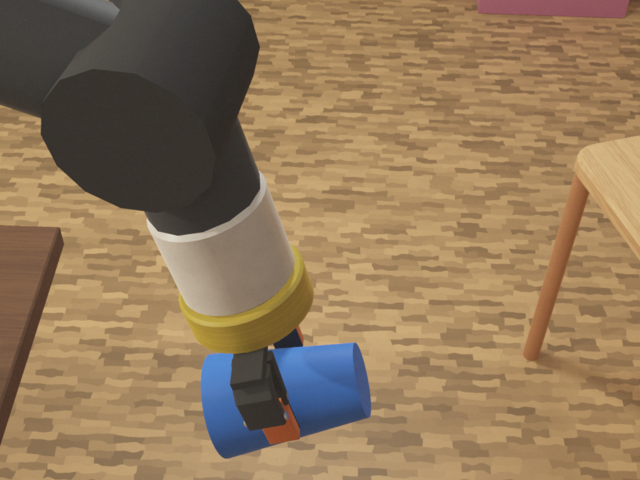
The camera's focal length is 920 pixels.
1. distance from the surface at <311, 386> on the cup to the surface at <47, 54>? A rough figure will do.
26 cm.
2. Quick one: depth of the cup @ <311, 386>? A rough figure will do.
58 cm.
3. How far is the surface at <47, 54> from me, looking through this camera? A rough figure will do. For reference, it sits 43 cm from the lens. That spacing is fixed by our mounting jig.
43 cm.
